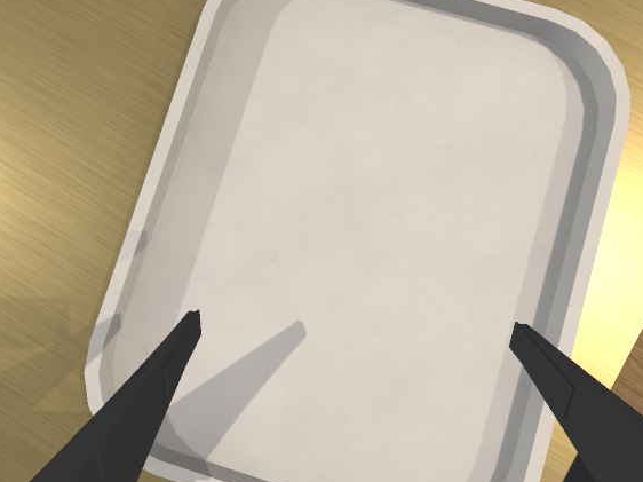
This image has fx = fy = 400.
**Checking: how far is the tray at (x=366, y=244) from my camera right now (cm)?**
23.3 centimeters

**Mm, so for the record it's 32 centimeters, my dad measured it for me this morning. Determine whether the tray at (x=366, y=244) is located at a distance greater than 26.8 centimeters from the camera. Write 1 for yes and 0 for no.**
1

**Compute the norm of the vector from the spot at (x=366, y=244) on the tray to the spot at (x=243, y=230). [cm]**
10 centimeters

